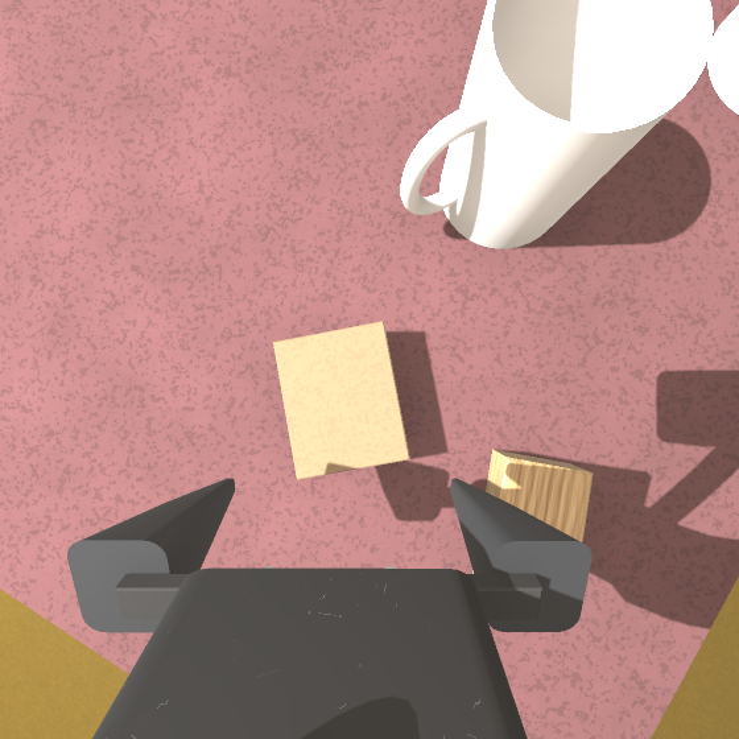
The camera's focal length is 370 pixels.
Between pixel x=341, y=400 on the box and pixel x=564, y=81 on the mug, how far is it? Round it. around 9 inches
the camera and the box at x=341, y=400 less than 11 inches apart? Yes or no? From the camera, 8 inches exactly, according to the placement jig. yes
